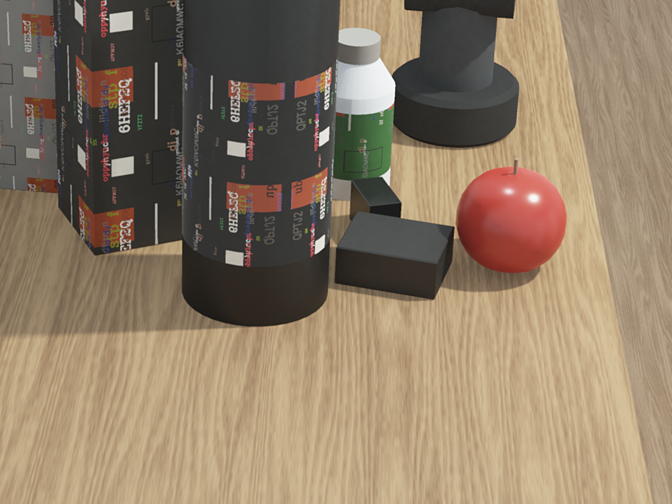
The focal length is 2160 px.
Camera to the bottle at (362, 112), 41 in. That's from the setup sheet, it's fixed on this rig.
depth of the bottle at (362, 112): 41 in.
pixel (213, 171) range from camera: 36 in.
